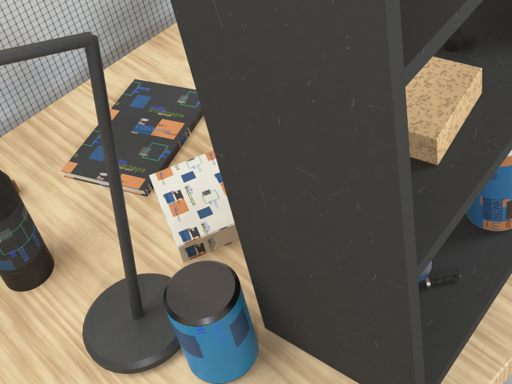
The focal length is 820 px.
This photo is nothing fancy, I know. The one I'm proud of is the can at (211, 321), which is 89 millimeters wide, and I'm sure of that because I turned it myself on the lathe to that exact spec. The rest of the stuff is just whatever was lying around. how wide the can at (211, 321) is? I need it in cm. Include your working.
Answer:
True span: about 8.9 cm (from the question)
So the width is 8.9 cm.
